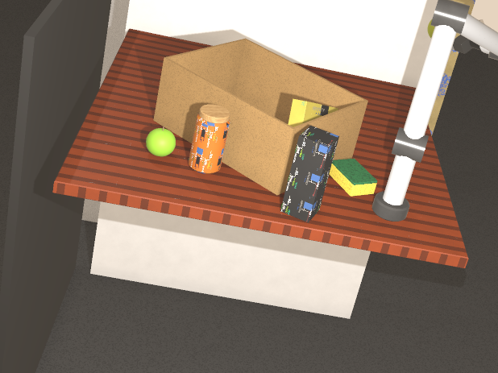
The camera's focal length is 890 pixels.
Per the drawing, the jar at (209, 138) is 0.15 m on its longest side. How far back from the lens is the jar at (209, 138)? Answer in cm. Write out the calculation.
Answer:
True size ≈ 15.0 cm (given)
Edges: (202, 172), (216, 105)
Apparent size = √((216 − 202)² + (172 − 105)²) = 68 px
Distance from the camera = focal length × true size / apparent size = 890 × 15.0 / 68 = 196.3 cm
